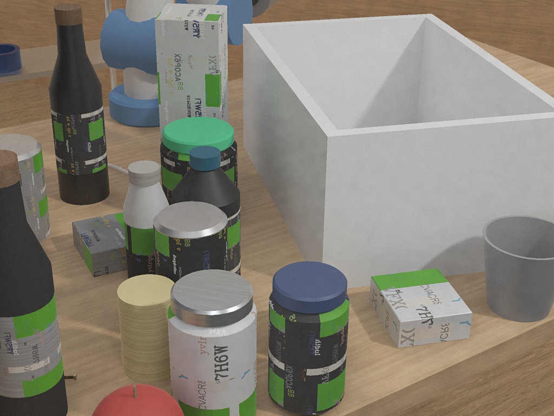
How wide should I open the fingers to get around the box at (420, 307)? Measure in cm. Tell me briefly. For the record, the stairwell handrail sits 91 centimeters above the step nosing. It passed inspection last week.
The box at (420, 307) has a width of 8.3 centimetres.
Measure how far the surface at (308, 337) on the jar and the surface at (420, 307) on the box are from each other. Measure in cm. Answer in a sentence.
Measured in 3D, the distance from the surface at (308, 337) on the jar to the surface at (420, 307) on the box is 17.3 centimetres.
